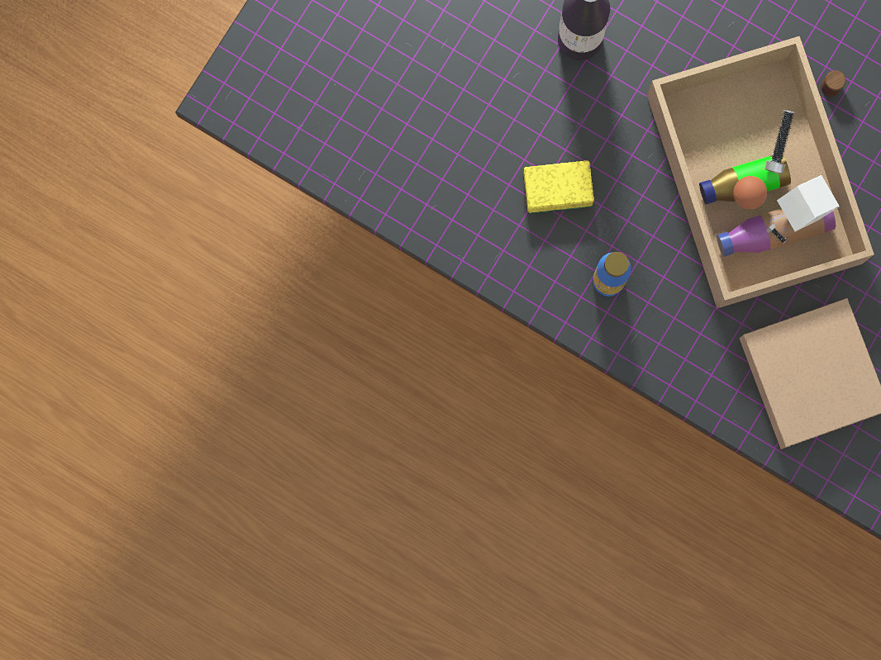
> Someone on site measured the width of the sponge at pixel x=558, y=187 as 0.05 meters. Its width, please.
0.05 meters
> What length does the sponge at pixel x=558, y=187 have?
0.07 meters
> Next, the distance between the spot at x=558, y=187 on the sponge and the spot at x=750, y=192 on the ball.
0.2 meters
